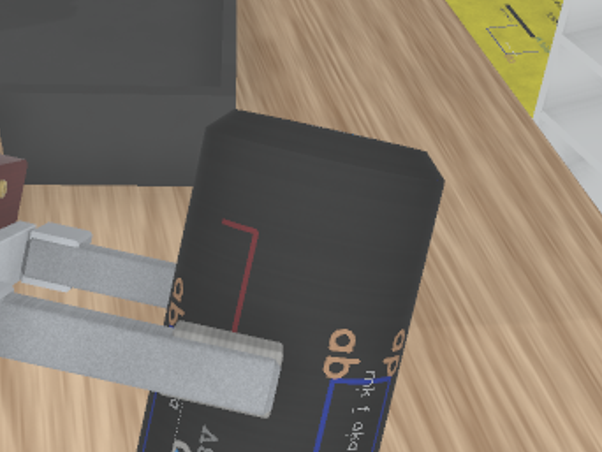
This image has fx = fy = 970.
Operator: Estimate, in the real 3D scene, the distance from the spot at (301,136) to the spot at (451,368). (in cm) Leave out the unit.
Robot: 35.3
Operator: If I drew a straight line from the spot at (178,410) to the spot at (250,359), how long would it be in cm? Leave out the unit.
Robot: 3.4
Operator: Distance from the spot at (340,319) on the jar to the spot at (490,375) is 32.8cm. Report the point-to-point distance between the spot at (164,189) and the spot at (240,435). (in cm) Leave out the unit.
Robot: 41.9
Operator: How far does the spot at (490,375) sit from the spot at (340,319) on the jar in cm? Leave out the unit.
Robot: 32.8
